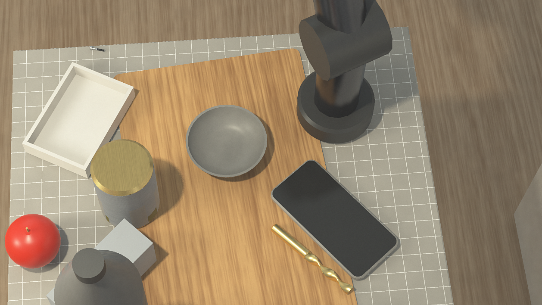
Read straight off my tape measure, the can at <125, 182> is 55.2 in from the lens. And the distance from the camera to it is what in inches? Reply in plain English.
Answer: The camera is separated from the can at <125, 182> by 55.2 in.
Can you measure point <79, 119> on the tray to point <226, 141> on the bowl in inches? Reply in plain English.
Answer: The segment joining point <79, 119> on the tray and point <226, 141> on the bowl has a length of 8.4 in.
